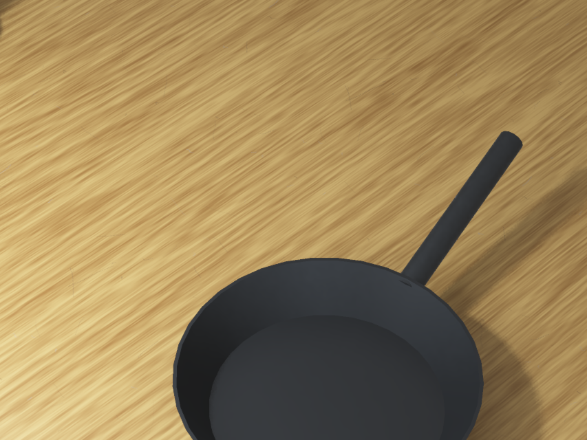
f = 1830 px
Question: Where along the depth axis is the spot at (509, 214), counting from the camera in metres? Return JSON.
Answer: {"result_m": 1.59}

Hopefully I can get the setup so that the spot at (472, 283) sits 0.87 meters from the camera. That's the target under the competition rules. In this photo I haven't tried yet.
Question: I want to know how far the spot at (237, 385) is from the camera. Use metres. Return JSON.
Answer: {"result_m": 1.45}

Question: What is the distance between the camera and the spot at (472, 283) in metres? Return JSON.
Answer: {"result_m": 1.53}

